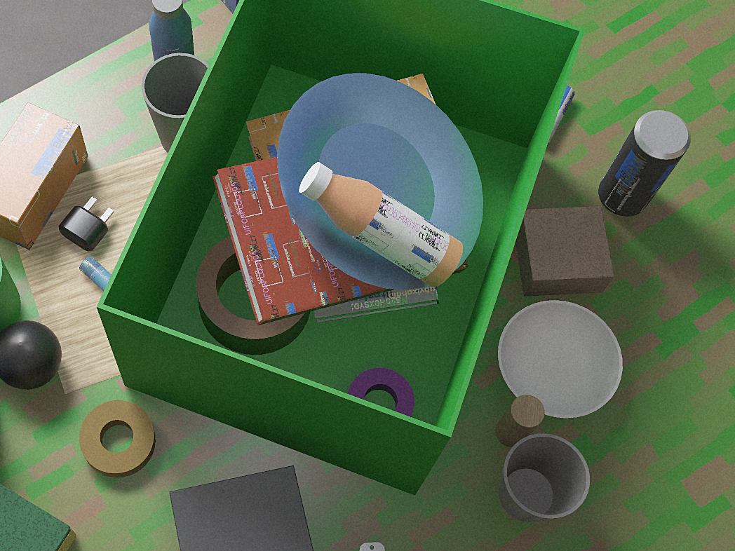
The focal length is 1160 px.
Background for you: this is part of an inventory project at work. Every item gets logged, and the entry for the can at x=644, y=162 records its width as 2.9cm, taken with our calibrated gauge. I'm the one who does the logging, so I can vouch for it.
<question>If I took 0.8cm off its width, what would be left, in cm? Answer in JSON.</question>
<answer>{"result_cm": 2.1}</answer>
